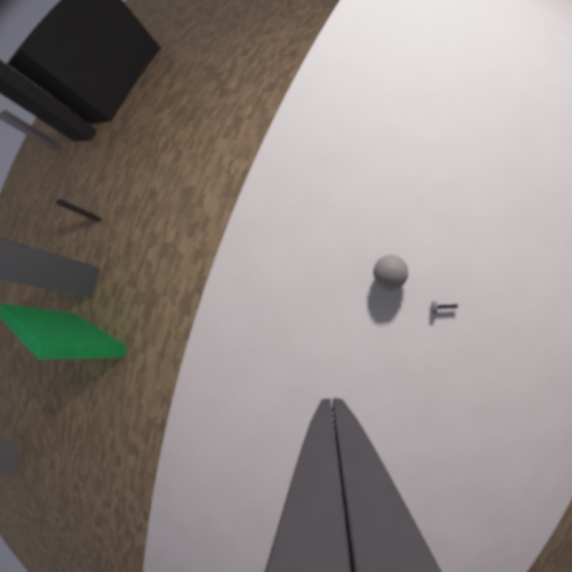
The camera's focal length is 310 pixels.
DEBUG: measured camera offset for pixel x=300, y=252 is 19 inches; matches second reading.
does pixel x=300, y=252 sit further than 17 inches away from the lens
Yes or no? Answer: yes
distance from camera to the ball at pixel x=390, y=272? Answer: 15.4 inches from the camera.
